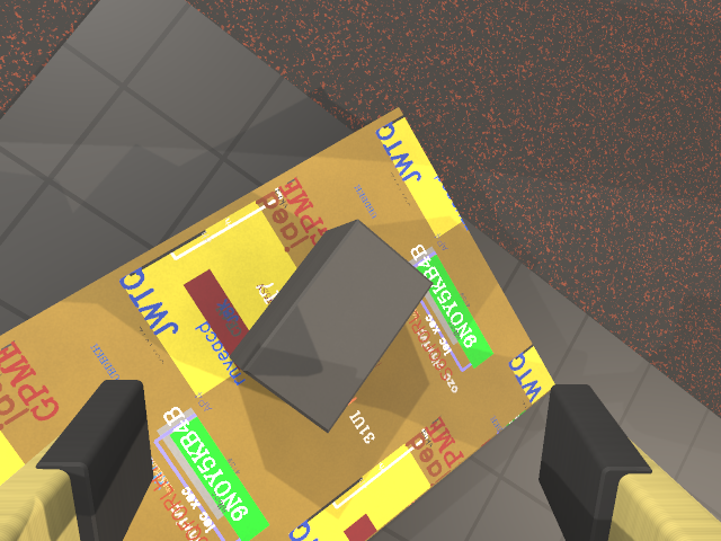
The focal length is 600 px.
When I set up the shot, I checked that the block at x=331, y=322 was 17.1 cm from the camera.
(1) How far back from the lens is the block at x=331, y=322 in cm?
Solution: 17.1
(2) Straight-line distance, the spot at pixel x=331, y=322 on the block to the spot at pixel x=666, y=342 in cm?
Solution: 19.4
